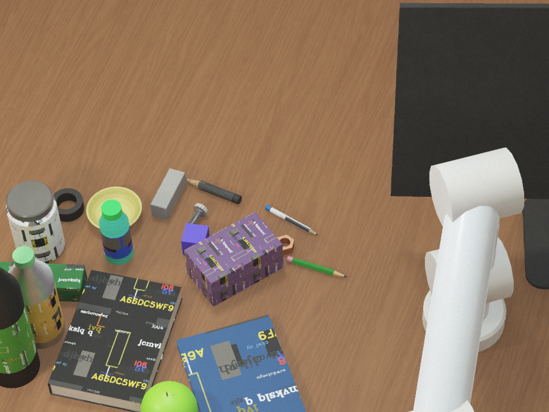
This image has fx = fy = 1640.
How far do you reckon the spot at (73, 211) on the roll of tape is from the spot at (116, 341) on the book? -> Somewhere around 0.26 metres.
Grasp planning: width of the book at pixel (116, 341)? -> Close to 0.14 metres.
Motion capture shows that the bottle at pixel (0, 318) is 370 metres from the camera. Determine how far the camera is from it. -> Roughly 2.22 metres. The 370 metres figure must have the wrong number or unit.
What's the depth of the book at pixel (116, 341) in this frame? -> Around 2.36 metres.
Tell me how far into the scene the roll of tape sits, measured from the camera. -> Looks like 2.52 metres.
